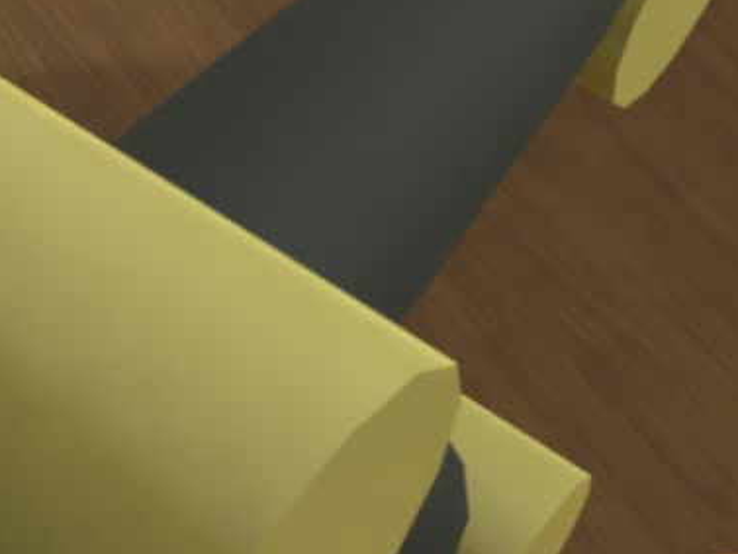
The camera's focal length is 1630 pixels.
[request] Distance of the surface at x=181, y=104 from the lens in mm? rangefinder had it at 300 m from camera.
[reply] It looks closer to 300 millimetres, so I'd double-check that 300 m.
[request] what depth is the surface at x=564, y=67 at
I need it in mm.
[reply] 410 millimetres
